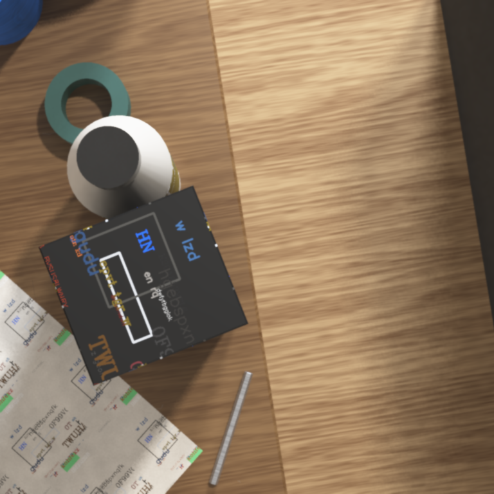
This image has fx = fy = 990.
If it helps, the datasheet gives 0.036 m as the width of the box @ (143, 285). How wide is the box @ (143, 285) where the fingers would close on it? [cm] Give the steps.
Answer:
True span = 3.6 cm, as given
So the width is 3.6 cm.
